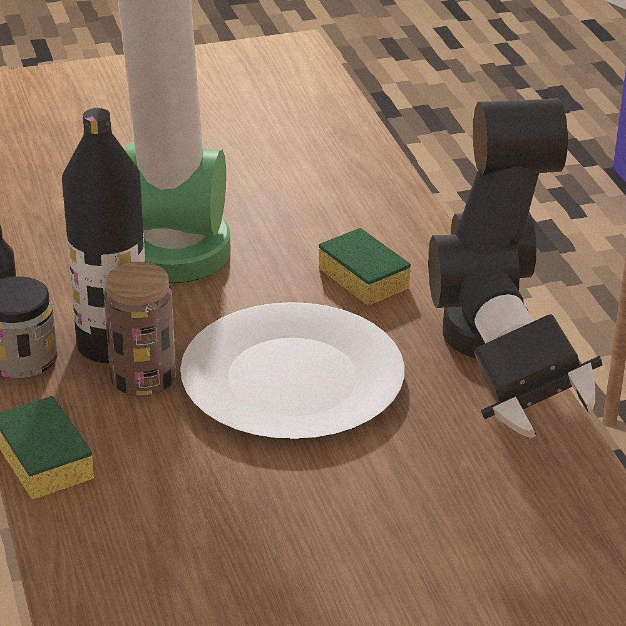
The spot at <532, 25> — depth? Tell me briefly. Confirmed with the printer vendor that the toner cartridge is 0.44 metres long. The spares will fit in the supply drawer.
The spot at <532, 25> sits about 4.76 metres away.
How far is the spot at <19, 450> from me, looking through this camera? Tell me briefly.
The depth is 1.81 metres.
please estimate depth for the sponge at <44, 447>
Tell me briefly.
It's about 1.81 metres away.
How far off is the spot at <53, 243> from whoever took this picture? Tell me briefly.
Estimated at 2.21 metres.
